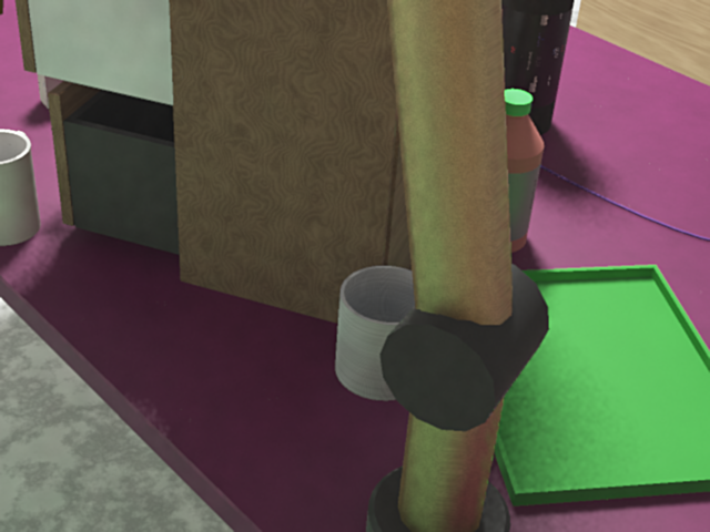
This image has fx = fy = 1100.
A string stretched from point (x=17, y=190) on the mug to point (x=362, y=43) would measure 397mm.
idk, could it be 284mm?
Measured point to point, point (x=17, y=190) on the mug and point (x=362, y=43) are 397mm apart.
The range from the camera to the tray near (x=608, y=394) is 942mm.
